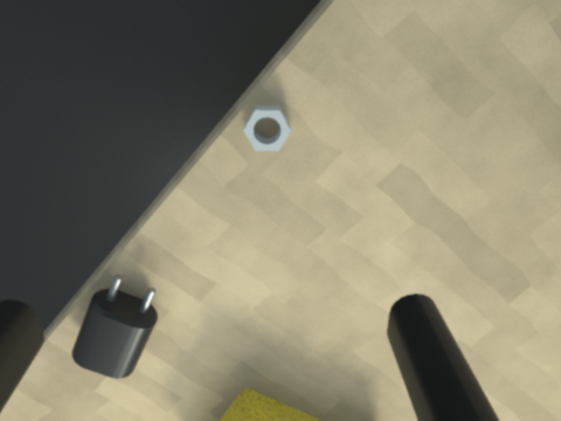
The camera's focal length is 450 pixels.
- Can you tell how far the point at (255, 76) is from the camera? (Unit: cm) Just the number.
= 90.3
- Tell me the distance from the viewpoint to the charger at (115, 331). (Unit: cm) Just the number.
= 23.8
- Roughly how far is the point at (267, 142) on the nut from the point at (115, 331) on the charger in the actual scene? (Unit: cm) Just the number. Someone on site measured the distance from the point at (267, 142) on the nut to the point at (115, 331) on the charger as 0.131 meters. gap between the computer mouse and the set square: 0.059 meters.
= 13.1
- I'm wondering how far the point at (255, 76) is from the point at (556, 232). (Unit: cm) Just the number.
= 74.1
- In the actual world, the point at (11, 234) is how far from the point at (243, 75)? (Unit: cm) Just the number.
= 67.4
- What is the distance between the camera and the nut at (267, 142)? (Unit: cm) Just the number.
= 21.3
